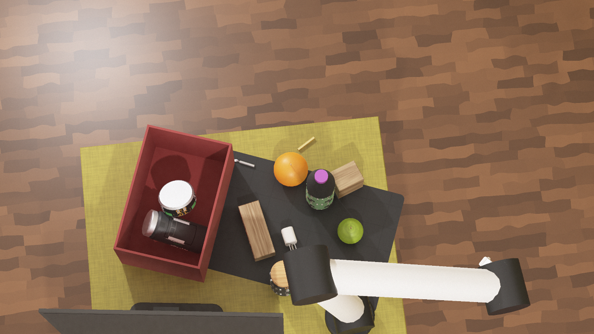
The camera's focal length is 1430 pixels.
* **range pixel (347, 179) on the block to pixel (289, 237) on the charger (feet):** 0.6
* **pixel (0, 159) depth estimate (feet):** 13.8
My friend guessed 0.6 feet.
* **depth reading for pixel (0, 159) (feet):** 13.8
